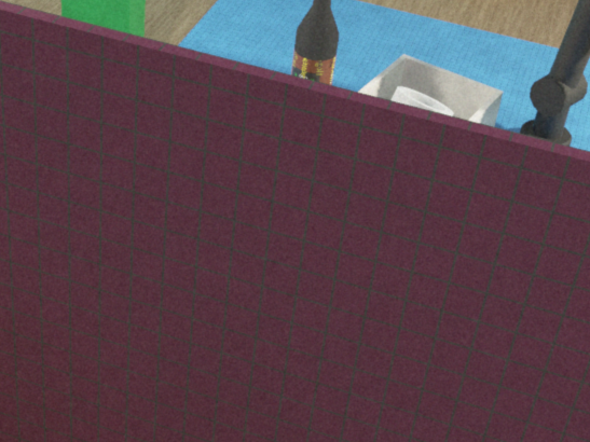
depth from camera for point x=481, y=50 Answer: 2.41 meters.
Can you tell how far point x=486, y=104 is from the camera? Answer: 2 meters.
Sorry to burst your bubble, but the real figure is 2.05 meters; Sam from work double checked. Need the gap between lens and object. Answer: 2.05 meters.
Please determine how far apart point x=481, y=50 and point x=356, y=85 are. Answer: 0.34 meters.
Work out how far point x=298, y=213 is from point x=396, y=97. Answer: 0.68 meters.
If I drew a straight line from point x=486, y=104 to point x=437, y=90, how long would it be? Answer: 0.13 meters.
